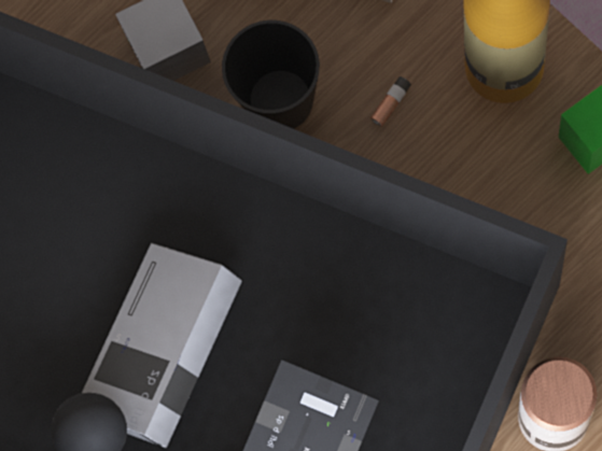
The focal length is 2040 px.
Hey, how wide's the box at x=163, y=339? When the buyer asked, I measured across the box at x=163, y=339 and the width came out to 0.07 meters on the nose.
0.07 meters
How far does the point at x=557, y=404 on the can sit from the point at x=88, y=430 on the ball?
0.31 meters
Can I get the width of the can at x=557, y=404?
0.05 meters
